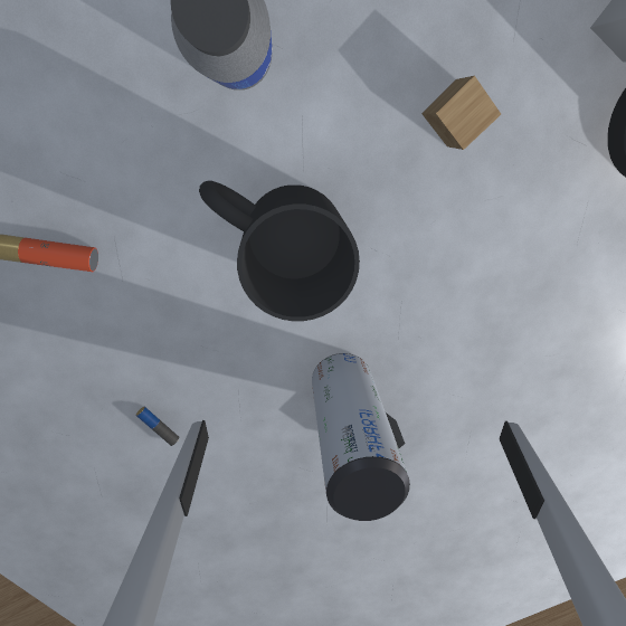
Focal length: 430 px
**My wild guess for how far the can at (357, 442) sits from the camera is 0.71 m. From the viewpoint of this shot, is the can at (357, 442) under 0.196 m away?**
no

